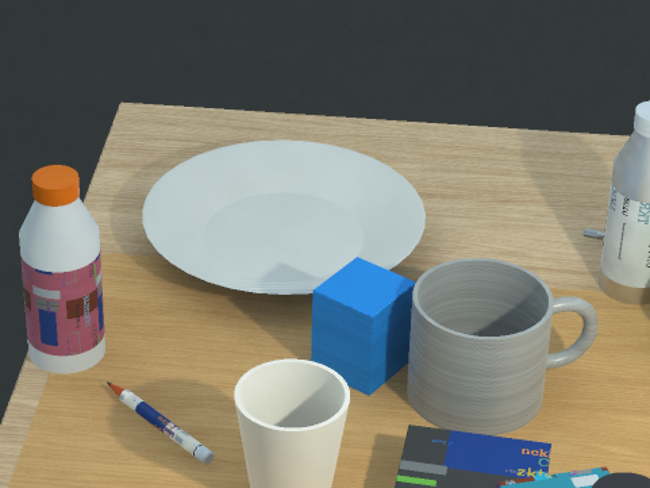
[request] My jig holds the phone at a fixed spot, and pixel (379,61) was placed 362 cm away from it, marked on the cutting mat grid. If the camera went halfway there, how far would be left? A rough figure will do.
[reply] 181 cm
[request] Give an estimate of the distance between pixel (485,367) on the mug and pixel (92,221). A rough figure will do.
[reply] approximately 34 cm
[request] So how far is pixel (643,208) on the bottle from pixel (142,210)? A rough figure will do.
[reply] approximately 45 cm
